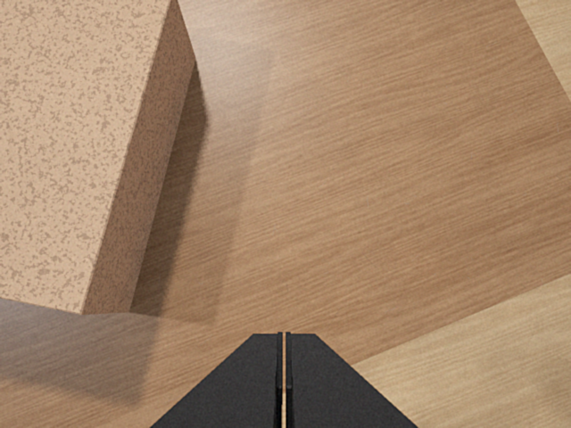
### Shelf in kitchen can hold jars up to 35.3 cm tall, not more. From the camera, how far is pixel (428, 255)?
~32 cm

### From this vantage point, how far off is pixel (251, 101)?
~34 cm

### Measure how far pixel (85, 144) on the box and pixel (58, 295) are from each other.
~8.2 cm

